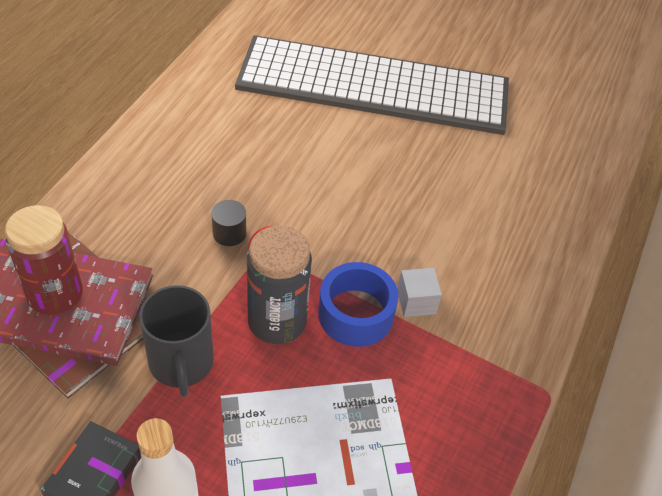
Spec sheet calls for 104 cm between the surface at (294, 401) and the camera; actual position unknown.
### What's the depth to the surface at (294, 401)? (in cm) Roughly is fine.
102 cm

